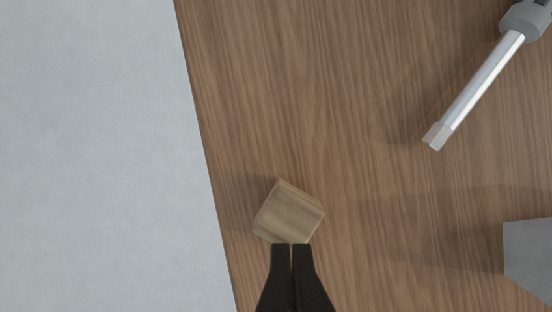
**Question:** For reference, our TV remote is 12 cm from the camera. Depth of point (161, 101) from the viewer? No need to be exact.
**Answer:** The z-distance from the camera to point (161, 101) is 86 cm.

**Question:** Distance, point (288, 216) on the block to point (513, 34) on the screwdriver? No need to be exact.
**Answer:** The direct distance between point (288, 216) on the block and point (513, 34) on the screwdriver works out to 11 cm.

